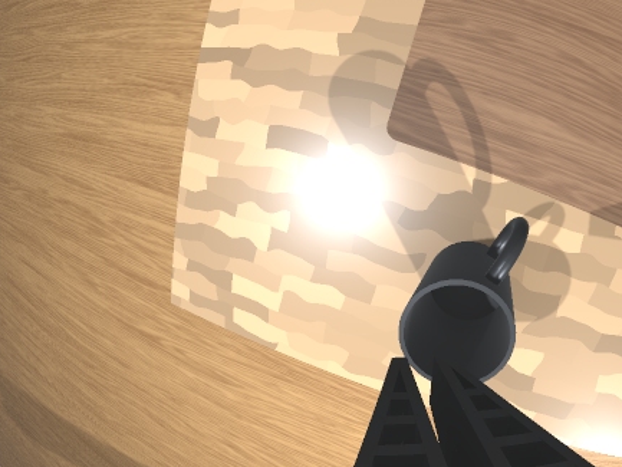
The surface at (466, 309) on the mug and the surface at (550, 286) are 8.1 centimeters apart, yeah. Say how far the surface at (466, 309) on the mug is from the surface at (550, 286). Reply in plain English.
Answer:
That's given as 8.1 centimeters.
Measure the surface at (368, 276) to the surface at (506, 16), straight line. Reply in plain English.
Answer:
I get 27.3 centimeters.
